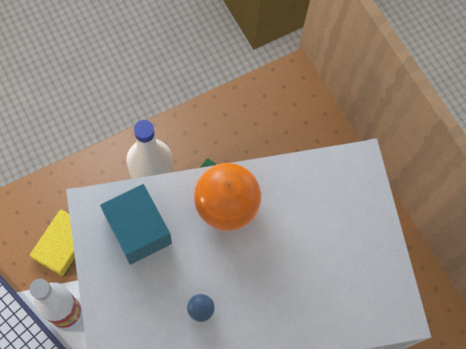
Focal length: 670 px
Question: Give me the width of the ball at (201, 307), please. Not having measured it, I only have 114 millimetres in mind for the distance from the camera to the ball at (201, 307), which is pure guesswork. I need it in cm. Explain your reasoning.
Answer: Depth ~ 73.4 cm
Edge pixels: (191, 317), (210, 298)
Size in the image = sqrt((210 - 191)**2 + (317 - 298)**2) = 27 px
Physical size = depth * size in the image / focal length = 73.4 * 27 / 670 = 3.0 cm
